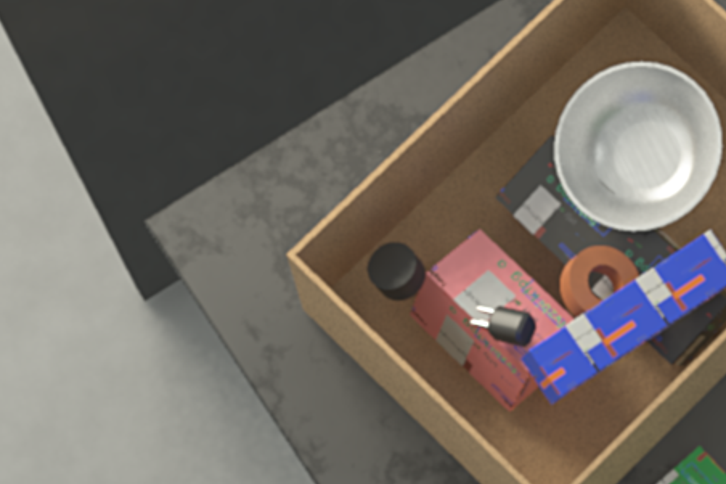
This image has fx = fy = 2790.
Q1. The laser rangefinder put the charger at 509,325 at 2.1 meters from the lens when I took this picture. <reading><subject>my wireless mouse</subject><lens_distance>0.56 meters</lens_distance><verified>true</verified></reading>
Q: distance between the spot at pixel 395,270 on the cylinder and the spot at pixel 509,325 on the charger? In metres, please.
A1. around 0.1 meters

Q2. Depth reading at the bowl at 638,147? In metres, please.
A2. around 2.17 meters

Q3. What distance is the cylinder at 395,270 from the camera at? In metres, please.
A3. around 2.14 meters

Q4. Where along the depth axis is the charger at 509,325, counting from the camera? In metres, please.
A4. 2.1 meters

